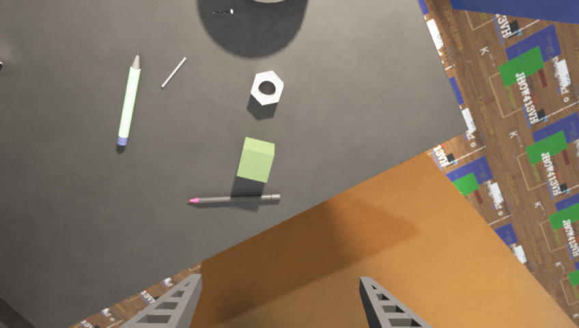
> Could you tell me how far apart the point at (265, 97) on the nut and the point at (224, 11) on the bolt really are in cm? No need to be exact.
10cm
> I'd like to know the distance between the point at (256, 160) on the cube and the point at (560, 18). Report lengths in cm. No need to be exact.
It's about 54cm.
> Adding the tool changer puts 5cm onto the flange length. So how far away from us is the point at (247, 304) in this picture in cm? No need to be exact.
Approximately 88cm.
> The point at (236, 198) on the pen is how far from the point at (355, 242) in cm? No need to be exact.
I'd say 44cm.
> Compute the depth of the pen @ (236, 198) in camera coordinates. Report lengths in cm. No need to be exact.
About 50cm from the camera.
